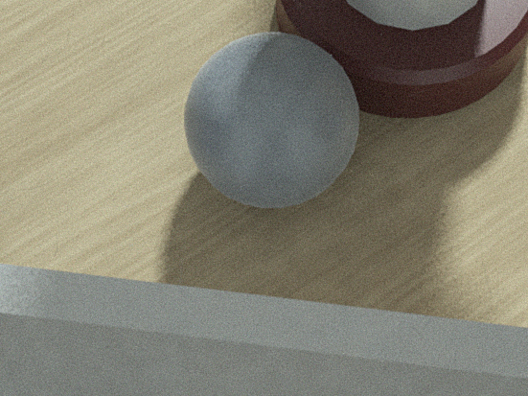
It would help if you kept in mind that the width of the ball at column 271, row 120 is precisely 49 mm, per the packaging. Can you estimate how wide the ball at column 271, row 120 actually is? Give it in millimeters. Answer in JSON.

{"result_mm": 49}

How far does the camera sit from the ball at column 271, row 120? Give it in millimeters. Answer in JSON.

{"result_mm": 306}

